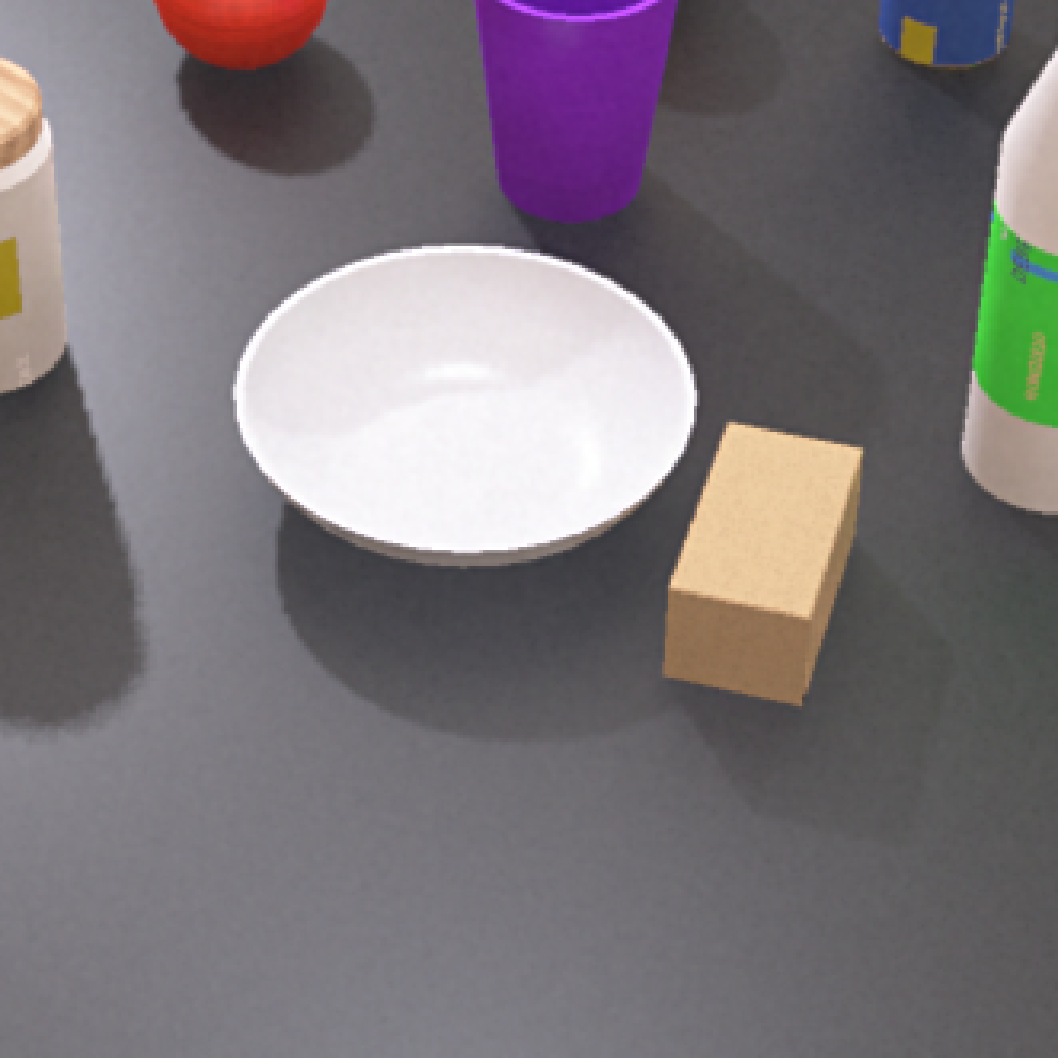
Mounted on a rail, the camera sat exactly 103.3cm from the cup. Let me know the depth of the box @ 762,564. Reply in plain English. The box @ 762,564 is at a depth of 91.8cm.
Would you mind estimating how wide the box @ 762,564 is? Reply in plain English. For the box @ 762,564, the width is 3.9cm.
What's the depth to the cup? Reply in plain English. Relative to the camera, the cup sits at a depth of 103.3cm.
